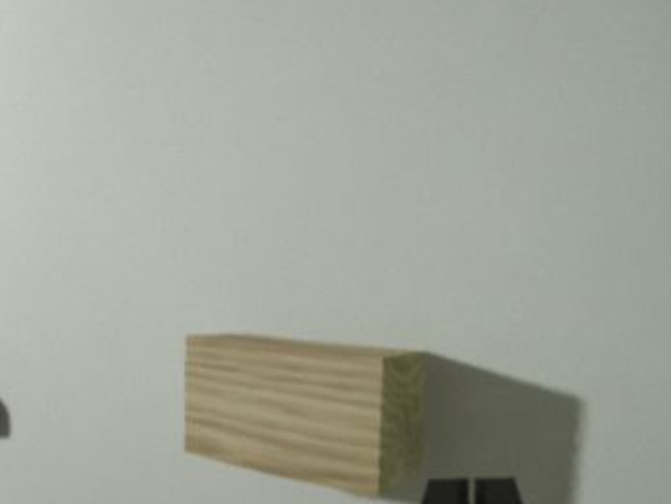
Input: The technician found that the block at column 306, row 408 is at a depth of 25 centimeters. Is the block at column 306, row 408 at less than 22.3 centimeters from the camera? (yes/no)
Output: No.
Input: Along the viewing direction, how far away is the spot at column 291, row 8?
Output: It's 34.4 centimeters away.
